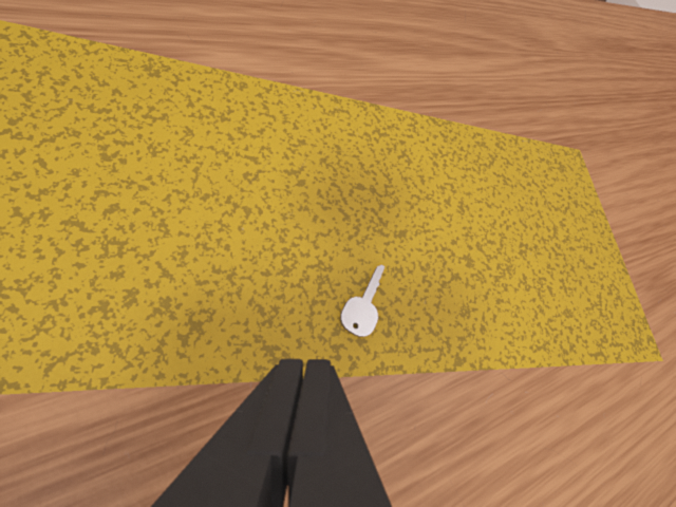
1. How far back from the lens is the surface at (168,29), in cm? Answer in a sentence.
The surface at (168,29) sits about 23.3 cm away.
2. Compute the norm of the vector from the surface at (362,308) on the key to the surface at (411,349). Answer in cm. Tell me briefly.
approx 4 cm
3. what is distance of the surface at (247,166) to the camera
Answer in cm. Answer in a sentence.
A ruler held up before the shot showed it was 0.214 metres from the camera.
It's 21.4 cm, as stated.
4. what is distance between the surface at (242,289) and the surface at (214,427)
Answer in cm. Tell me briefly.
Straight line: 7 cm.
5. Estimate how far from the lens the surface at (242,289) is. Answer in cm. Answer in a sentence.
It's 18.4 cm away.
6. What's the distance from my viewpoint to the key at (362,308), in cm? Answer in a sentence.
That's 19.8 cm.
